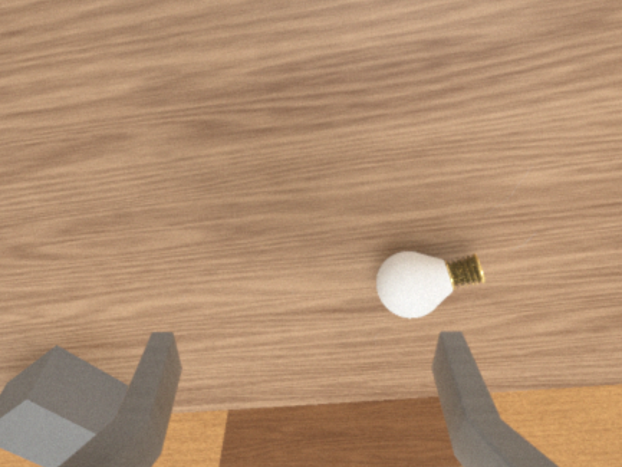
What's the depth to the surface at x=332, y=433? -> 150.7 cm
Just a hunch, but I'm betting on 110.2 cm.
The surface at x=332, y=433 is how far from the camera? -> 150.7 cm
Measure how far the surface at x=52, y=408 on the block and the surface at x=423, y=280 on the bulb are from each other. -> 20.7 cm
